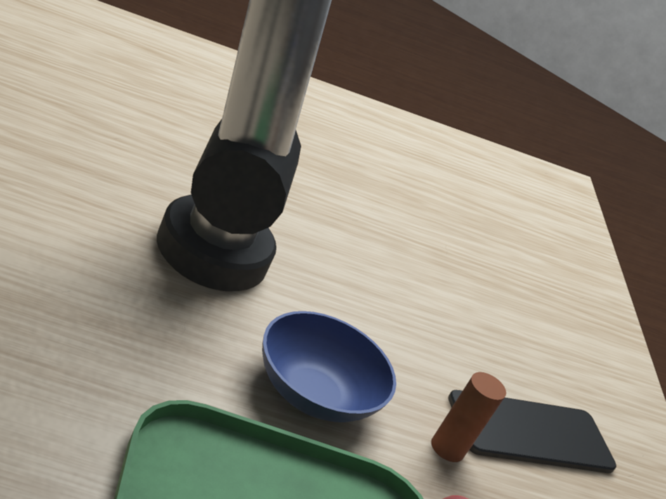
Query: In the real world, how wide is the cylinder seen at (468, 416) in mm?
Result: Width-wise, the cylinder seen at (468, 416) comes in at 32 mm.
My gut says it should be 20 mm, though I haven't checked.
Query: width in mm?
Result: The width of the cylinder seen at (468, 416) is 32 mm.
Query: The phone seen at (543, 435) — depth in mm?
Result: The range from the camera to the phone seen at (543, 435) is 1074 mm.
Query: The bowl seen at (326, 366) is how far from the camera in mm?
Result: The scene depth at the bowl seen at (326, 366) is 1052 mm.
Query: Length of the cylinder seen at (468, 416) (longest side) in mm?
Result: The overall length of the cylinder seen at (468, 416) works out to 87 mm.
